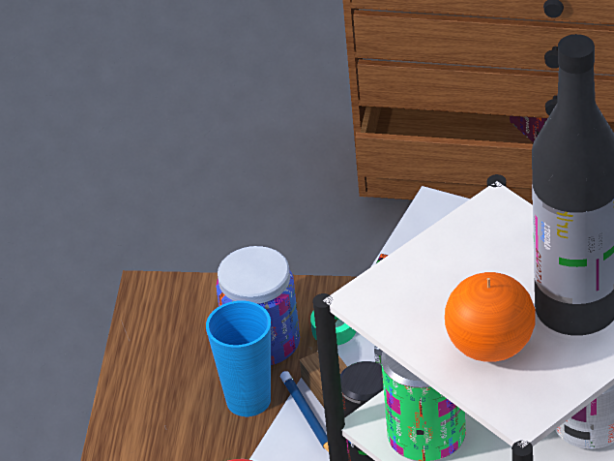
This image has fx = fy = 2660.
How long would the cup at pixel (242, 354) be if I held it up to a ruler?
0.12 m

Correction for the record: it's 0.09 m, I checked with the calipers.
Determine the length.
0.09 m

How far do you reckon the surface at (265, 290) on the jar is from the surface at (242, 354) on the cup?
0.06 m

